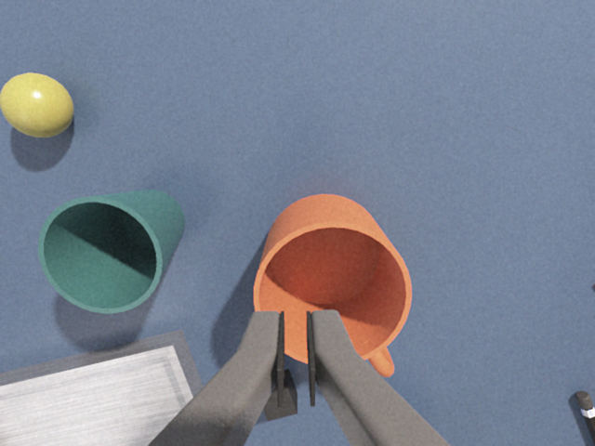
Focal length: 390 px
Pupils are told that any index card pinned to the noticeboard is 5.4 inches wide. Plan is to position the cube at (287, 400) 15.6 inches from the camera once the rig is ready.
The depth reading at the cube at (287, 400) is 11.9 inches.
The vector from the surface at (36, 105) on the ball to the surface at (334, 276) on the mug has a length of 8.8 inches.
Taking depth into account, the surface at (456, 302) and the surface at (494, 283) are 1.3 inches apart.
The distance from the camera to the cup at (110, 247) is 10.6 inches.
